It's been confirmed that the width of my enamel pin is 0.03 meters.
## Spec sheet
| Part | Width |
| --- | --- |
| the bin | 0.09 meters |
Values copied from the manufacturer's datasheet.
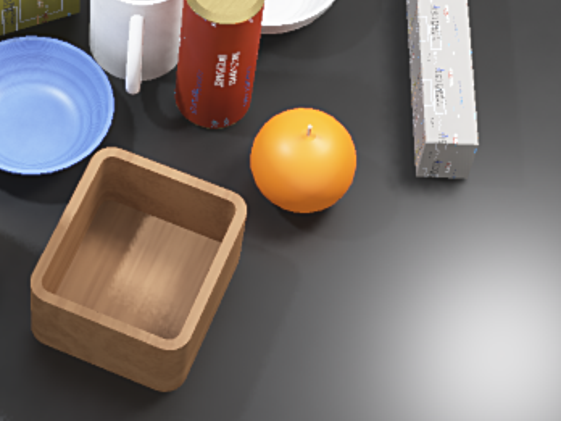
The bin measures 0.09 meters across.
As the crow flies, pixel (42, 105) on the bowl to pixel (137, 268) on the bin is 0.11 meters.
